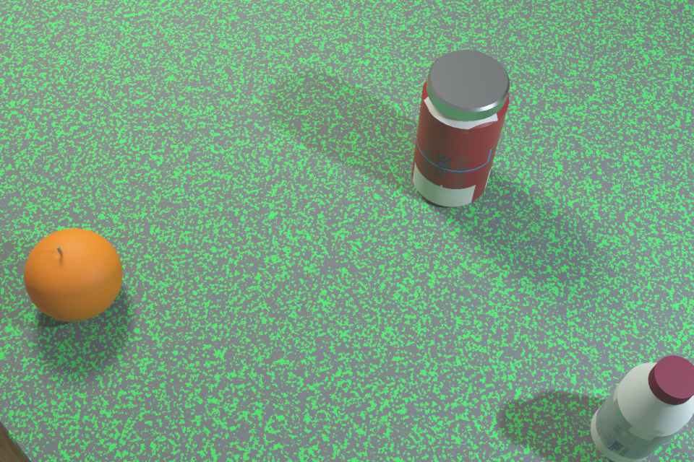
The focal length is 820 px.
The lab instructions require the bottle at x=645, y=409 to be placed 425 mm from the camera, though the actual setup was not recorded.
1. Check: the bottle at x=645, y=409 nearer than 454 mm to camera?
no
